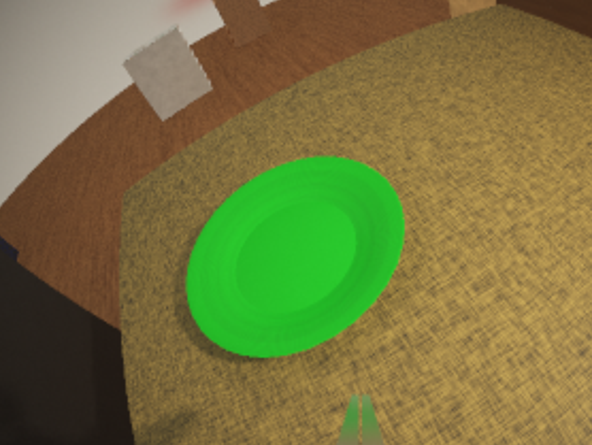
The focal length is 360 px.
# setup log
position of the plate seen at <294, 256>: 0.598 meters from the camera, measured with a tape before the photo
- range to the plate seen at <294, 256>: 0.598 meters
